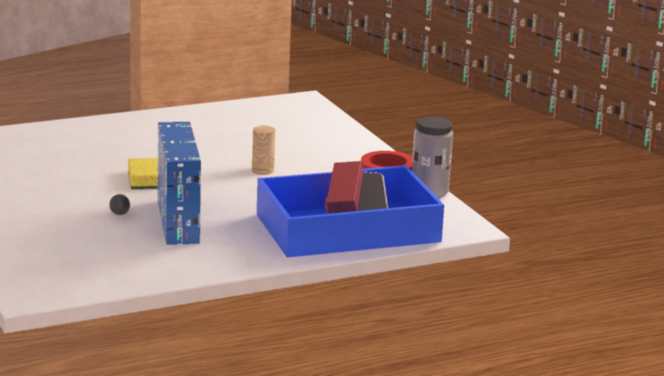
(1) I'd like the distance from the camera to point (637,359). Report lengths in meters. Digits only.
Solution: 4.76
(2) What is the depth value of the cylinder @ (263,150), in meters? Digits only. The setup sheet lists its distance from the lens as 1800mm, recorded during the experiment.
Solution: 1.8
